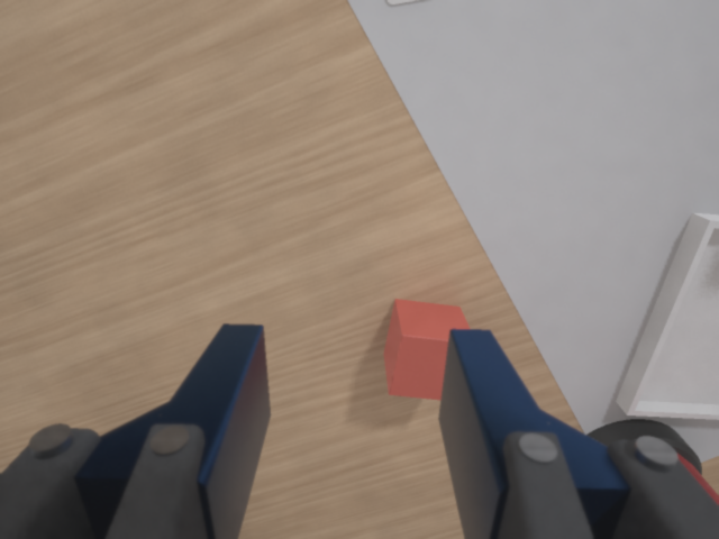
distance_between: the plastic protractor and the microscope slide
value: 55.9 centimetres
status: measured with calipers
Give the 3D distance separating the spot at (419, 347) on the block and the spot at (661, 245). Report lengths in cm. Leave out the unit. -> 15
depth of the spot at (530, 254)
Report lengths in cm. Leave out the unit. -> 25.1
